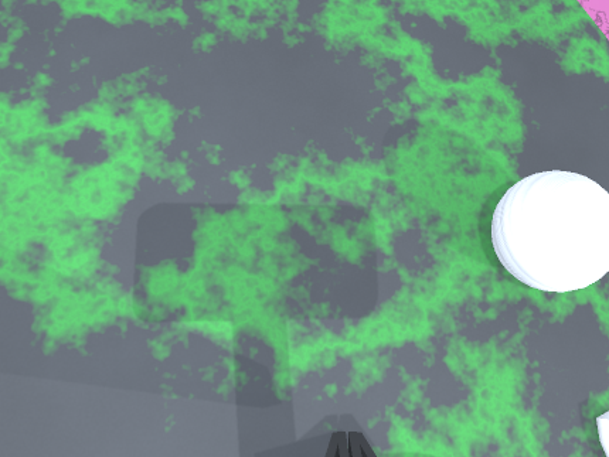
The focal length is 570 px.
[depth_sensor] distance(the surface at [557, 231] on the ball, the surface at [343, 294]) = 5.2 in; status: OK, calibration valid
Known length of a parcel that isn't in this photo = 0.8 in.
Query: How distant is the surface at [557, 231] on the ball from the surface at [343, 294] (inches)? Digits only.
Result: 5.2
